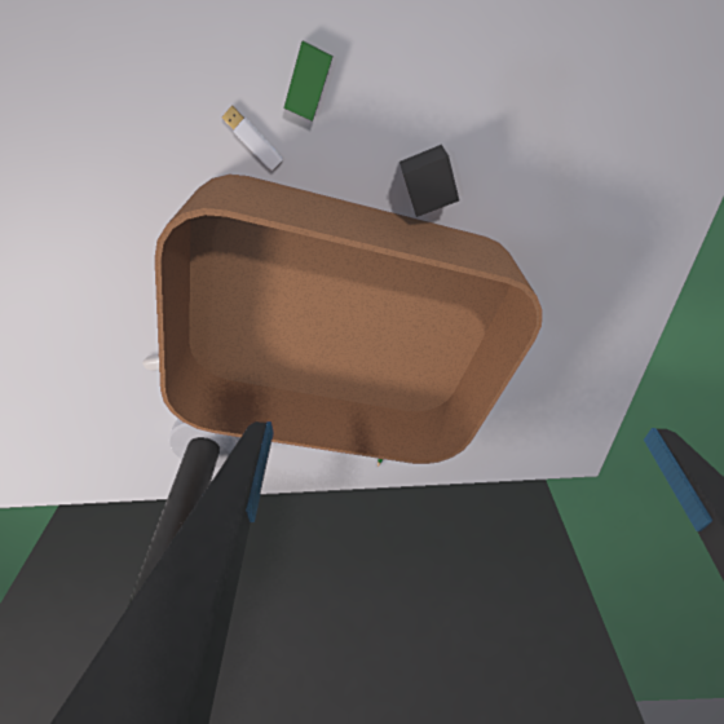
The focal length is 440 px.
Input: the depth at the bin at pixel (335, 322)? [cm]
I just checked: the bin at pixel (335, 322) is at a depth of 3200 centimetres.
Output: That 3200 centimetres doesn't fit this picture. I'd estimate 45.9 centimetres.
